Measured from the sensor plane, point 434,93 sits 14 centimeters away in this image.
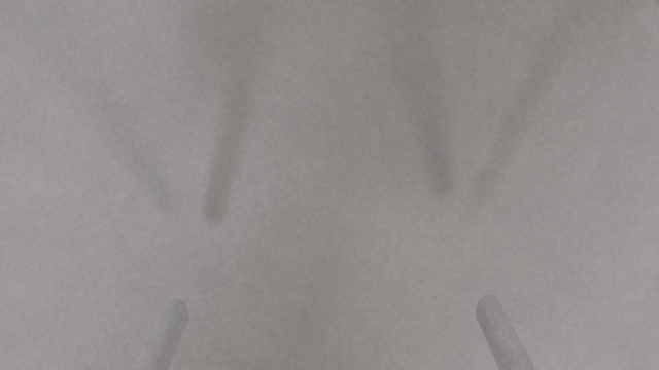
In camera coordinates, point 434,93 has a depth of 14 centimeters.
